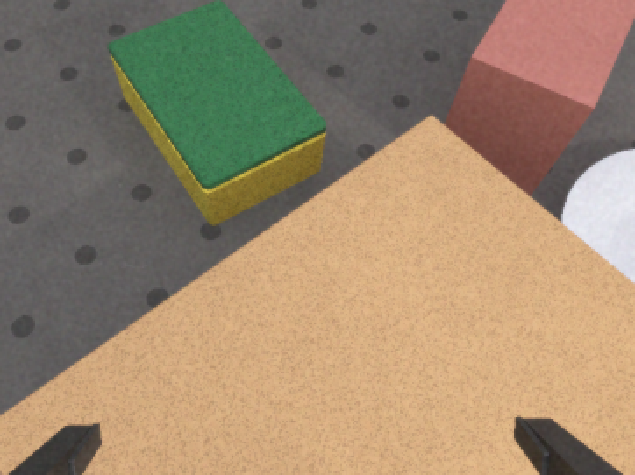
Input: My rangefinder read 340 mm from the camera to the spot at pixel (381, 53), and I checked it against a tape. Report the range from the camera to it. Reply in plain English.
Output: It's 340 mm away.
